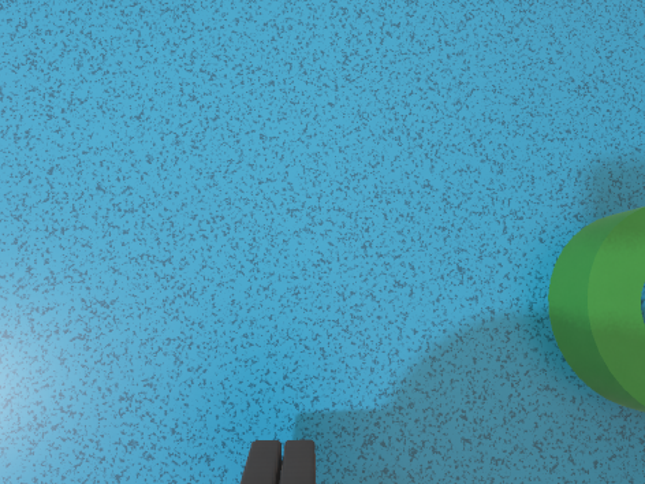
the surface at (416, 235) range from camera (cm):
15.3
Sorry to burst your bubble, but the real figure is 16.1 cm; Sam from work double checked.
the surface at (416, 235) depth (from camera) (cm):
16.1
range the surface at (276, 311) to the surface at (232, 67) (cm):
8.6
